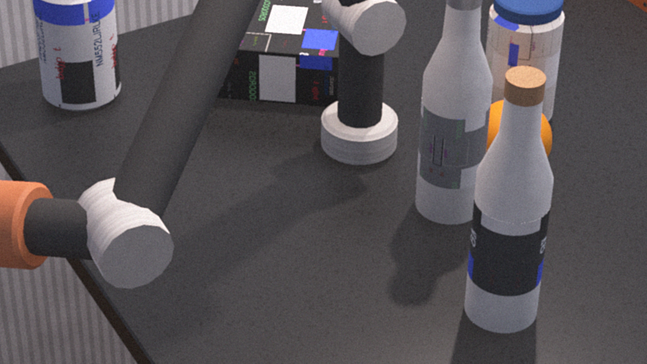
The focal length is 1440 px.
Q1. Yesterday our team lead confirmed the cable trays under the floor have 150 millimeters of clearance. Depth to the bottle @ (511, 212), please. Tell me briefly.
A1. The bottle @ (511, 212) is at a depth of 1109 millimeters.

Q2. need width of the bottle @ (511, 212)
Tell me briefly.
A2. Measured across, the bottle @ (511, 212) comes to 59 millimeters.

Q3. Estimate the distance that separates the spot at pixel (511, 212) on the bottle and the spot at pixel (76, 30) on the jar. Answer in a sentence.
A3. The vector from the spot at pixel (511, 212) on the bottle to the spot at pixel (76, 30) on the jar has a length of 492 millimeters.

